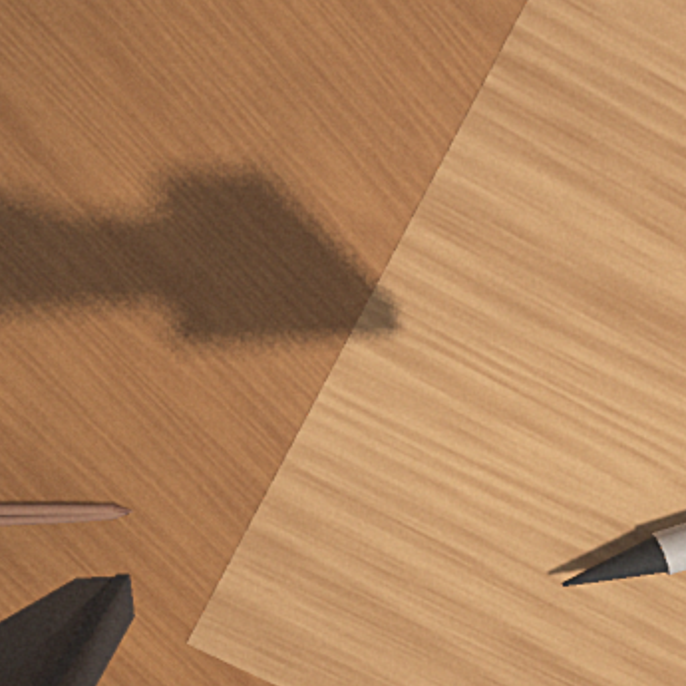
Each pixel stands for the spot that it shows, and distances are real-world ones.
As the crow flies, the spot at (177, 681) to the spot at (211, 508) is 6.2 cm.
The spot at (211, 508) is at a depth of 24.5 cm.
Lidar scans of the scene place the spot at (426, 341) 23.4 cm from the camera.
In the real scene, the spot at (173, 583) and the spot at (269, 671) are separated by 4.3 cm, point to point.
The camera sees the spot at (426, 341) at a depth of 23.4 cm.
